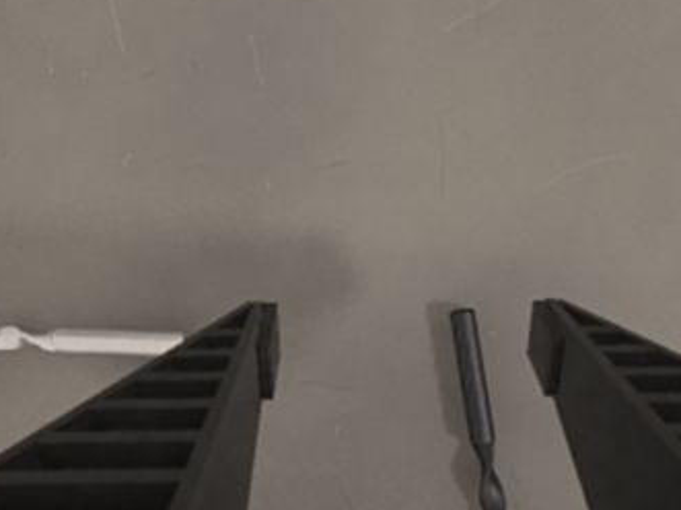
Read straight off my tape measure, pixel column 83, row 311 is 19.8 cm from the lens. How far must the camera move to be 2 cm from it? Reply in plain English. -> Going by the figure you gave, it's 17.8 cm.
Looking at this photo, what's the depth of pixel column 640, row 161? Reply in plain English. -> The range from the camera to pixel column 640, row 161 is 16.5 cm.
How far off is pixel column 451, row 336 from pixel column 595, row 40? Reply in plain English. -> Between pixel column 595, row 40 and pixel column 451, row 336, the distance is 8 cm.
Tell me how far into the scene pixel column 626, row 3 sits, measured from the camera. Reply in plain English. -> The distance between the lens and pixel column 626, row 3 is 16.4 cm.
